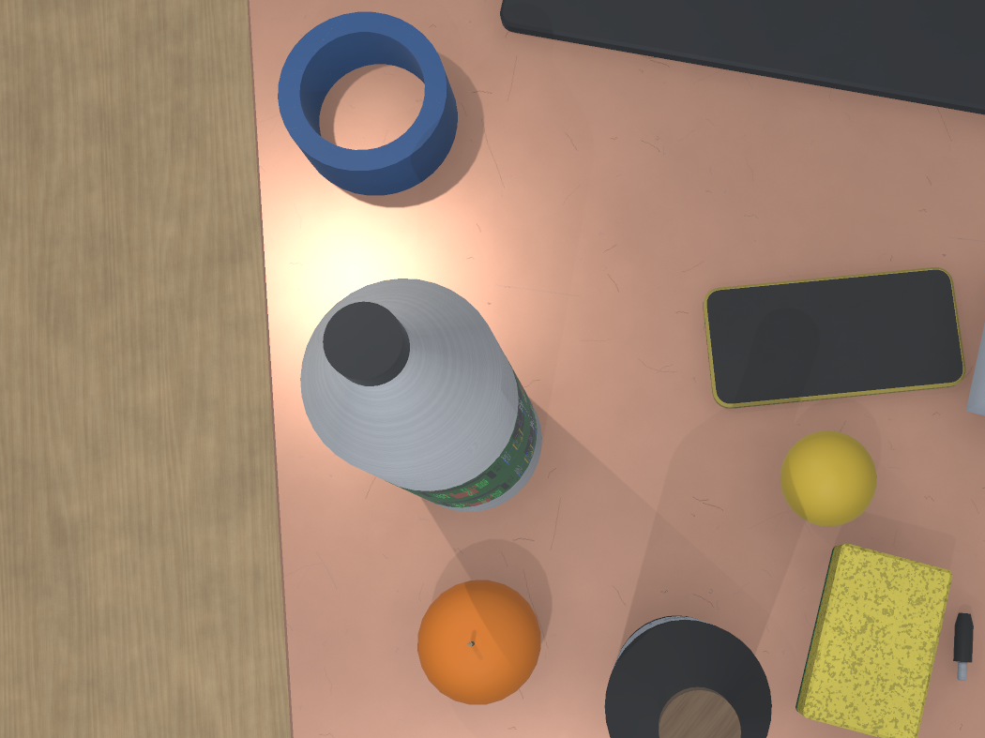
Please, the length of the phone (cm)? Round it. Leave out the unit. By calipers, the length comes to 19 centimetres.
19
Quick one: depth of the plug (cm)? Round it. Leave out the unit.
92
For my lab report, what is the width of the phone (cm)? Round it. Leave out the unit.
9
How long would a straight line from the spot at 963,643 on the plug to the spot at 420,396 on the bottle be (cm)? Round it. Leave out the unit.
48
